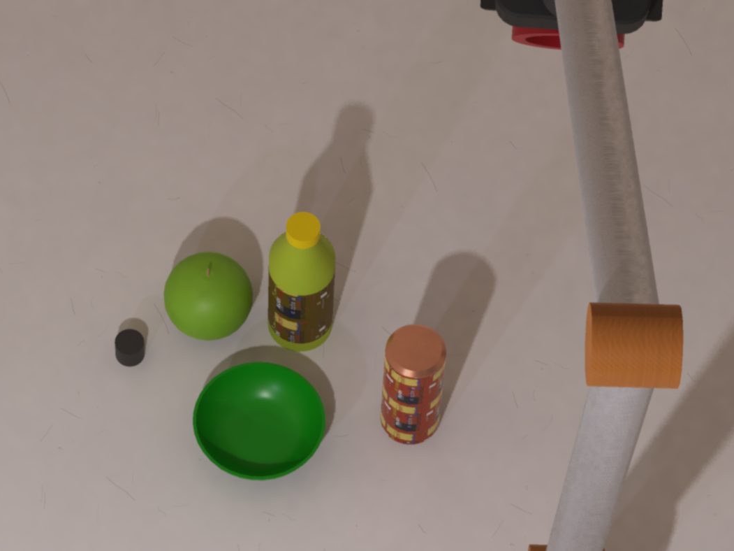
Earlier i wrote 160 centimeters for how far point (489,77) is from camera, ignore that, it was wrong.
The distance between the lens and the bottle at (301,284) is 318 centimeters.
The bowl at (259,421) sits 324 centimeters from the camera.
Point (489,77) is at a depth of 344 centimeters.
